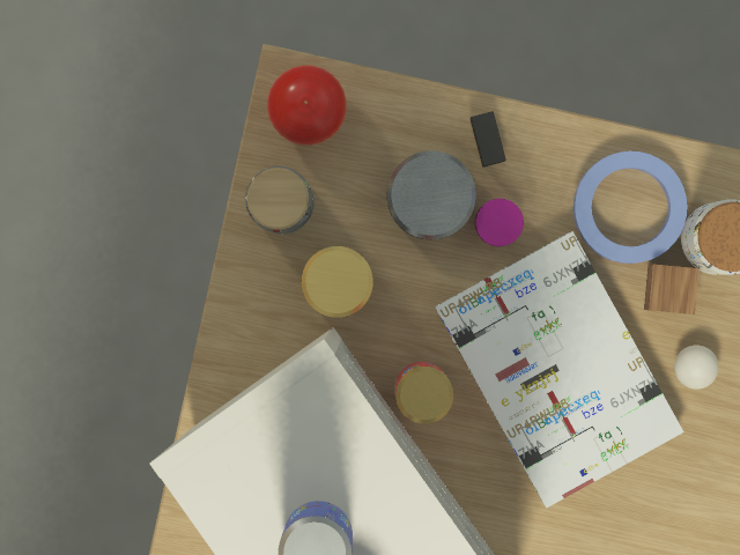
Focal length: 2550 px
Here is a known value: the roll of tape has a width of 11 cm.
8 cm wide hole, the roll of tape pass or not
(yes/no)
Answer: no
